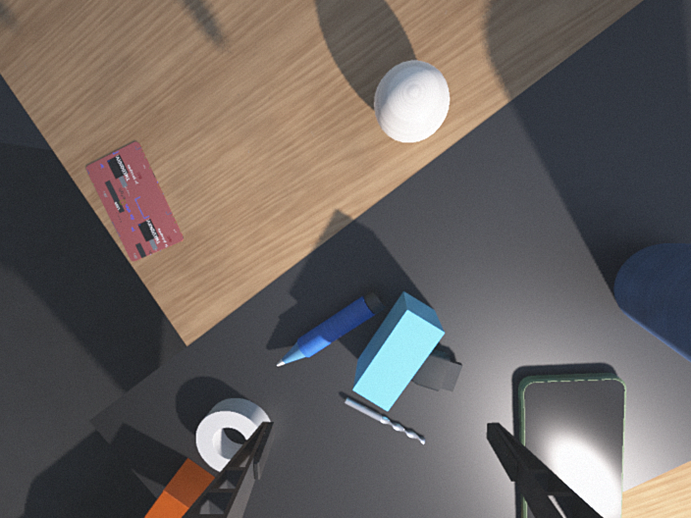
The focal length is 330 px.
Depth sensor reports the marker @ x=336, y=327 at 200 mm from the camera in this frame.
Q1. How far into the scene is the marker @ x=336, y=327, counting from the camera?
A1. 200 mm

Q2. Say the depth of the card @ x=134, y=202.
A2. about 215 mm

